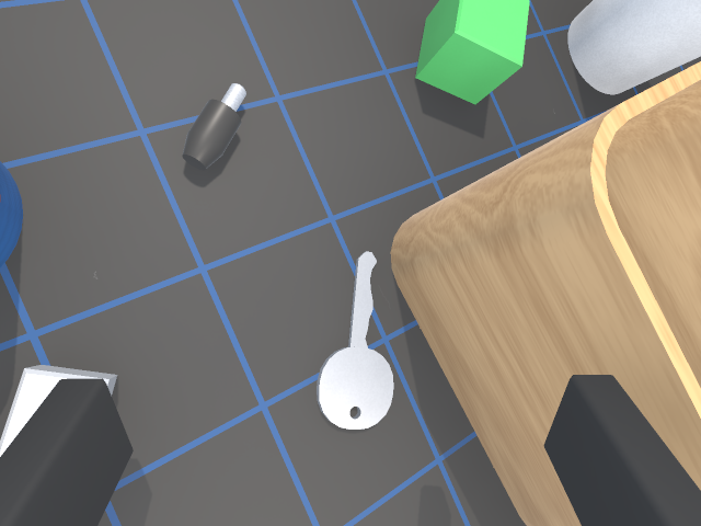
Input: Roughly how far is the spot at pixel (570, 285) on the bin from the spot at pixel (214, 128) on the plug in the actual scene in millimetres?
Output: 108 millimetres
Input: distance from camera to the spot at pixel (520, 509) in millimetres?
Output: 154 millimetres
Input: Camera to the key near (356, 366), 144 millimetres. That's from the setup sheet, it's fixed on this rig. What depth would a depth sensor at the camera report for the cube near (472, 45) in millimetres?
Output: 152 millimetres
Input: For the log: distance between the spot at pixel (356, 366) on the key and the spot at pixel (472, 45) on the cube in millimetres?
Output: 123 millimetres
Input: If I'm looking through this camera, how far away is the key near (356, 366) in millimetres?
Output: 144 millimetres
